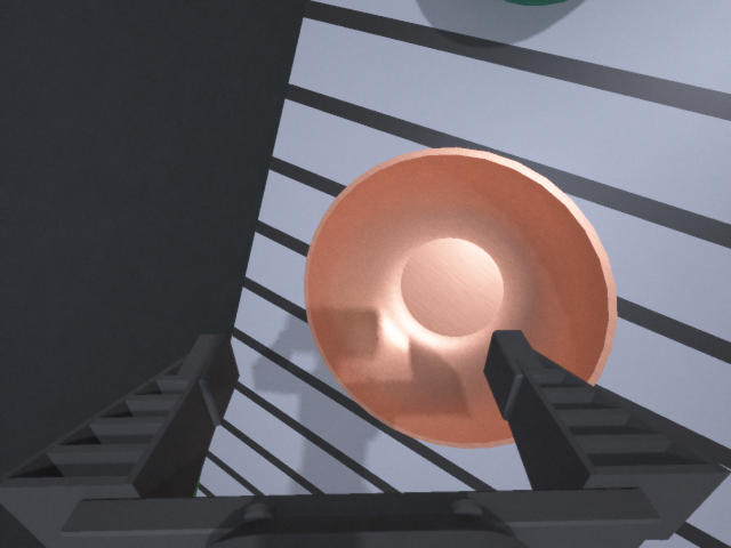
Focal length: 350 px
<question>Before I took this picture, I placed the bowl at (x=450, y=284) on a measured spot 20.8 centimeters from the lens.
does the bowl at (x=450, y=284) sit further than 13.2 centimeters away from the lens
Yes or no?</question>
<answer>yes</answer>
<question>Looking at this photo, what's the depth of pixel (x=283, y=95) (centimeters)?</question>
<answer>70.1 centimeters</answer>
